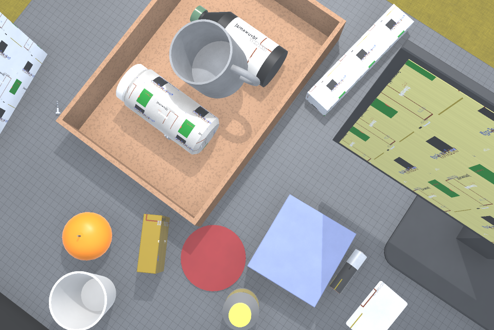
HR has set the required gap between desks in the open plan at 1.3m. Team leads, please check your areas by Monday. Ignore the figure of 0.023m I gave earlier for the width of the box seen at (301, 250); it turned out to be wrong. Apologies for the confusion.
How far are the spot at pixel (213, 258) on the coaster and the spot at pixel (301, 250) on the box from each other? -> About 0.144m.
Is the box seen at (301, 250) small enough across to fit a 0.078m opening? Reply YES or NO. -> NO.
